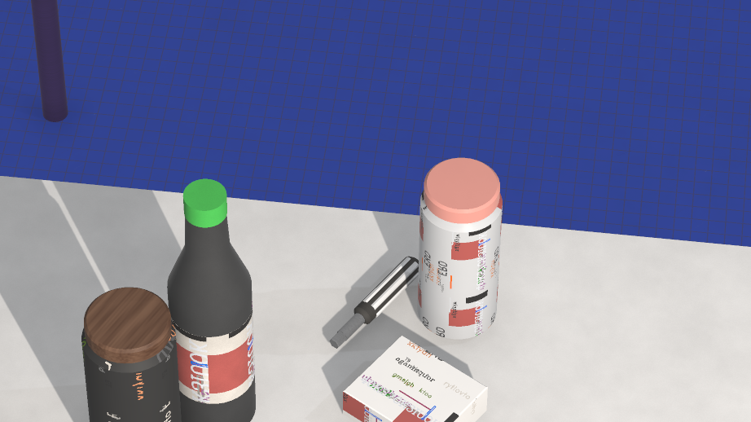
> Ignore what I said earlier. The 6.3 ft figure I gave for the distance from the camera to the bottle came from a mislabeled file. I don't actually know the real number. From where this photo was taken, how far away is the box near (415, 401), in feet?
7.5 ft
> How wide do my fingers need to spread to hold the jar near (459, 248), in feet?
0.2 ft
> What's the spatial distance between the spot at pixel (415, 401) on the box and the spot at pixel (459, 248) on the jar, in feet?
0.4 ft
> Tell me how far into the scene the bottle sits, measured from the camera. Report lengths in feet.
7.2 ft
